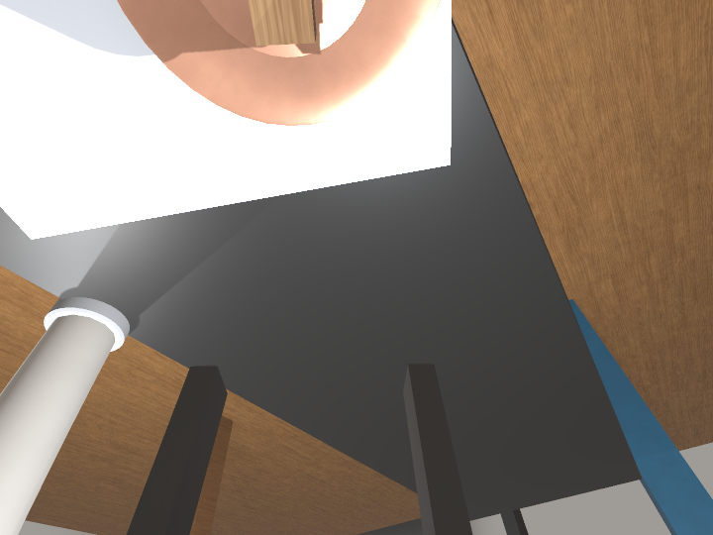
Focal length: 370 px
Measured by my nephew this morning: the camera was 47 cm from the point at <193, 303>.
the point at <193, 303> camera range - 47 cm
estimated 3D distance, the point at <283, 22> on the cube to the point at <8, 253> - 39.8 cm
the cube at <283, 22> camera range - 24.2 cm
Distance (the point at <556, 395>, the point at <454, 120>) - 58.2 cm
